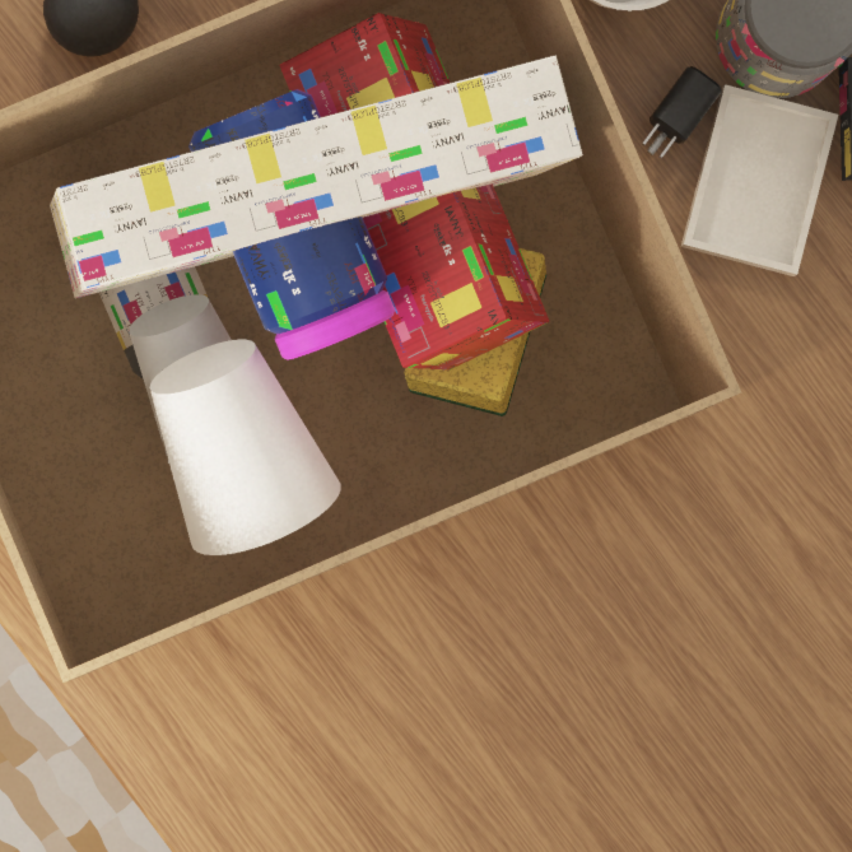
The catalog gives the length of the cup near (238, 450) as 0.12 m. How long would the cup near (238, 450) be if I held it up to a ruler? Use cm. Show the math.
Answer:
True size ≈ 12.0 cm (given)
There's nothing to calculate: the length is 12.0 cm.
